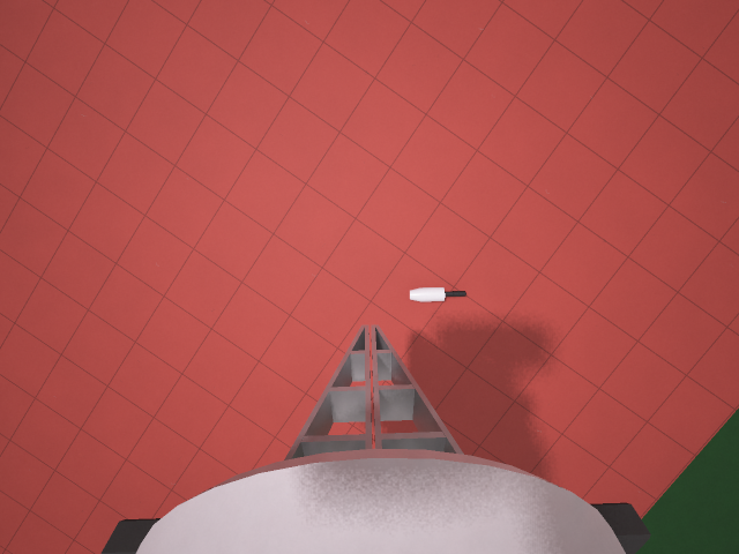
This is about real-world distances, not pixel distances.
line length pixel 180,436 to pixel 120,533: 192 millimetres.
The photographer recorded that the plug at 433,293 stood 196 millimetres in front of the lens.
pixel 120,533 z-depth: 61 millimetres.
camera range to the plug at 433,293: 196 millimetres.
